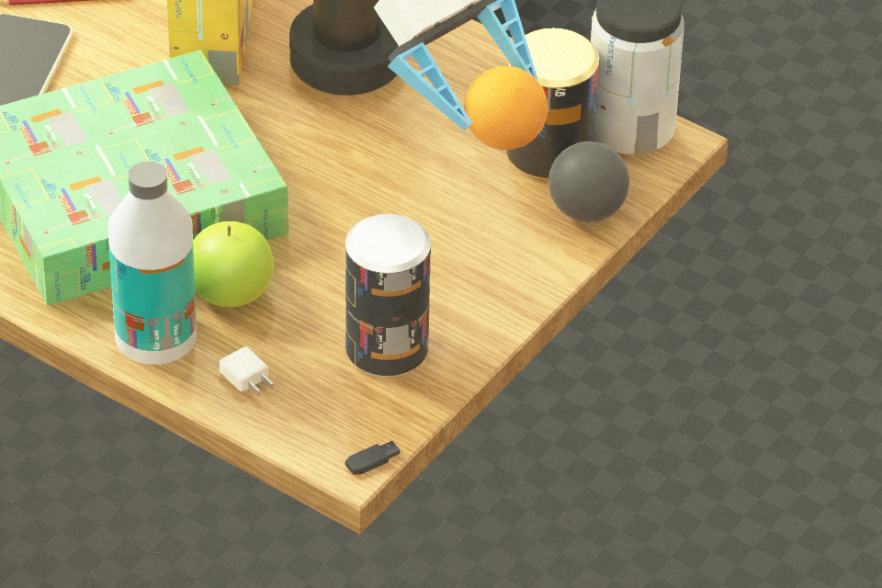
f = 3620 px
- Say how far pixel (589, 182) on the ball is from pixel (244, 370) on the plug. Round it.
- 1 foot
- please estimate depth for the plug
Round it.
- 9 feet
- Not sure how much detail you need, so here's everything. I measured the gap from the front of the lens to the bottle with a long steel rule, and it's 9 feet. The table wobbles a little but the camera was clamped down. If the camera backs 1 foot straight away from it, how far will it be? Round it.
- 10 feet
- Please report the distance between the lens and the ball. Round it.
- 9 feet
